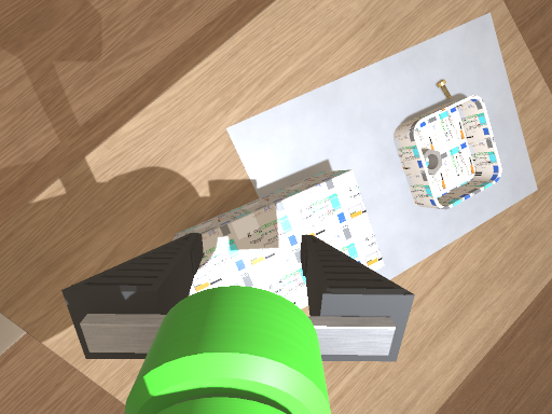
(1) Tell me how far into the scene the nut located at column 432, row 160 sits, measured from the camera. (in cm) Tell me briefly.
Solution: About 40.7 centimetres.
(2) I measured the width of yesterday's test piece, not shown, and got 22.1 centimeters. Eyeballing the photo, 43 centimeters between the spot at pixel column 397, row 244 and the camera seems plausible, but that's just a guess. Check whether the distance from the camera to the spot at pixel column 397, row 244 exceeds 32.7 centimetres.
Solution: yep
